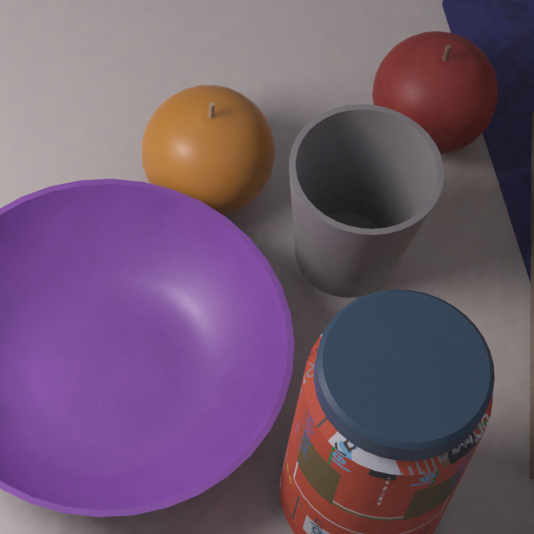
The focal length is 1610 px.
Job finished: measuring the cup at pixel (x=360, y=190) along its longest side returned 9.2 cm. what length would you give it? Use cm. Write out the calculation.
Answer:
Actual size = 9.2 cm (from the question)
There's nothing to calculate: the length is 9.2 cm.
